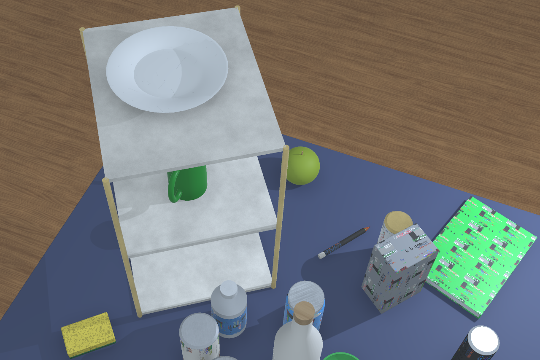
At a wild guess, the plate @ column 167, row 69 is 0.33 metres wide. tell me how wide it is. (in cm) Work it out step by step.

Depth ~ 107.9 cm
Edge pixels: (106, 69), (228, 69)
Size in pixels = 228 - 106 = 122 px
Focal length ~ 710 px
Actual size = depth * size in pixels / focal length = 107.9 * 122 / 710 = 18.5 cm
